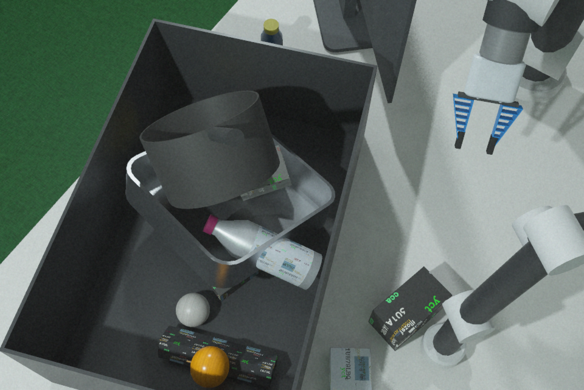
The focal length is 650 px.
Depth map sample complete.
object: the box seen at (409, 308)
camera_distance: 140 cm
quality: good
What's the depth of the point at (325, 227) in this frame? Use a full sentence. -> The point at (325, 227) is at a depth of 158.1 cm.
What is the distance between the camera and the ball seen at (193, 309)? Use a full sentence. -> The depth of the ball seen at (193, 309) is 141.3 cm.
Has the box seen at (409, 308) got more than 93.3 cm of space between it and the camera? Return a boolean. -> true
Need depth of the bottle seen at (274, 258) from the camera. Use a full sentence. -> The camera depth at the bottle seen at (274, 258) is 135.8 cm.
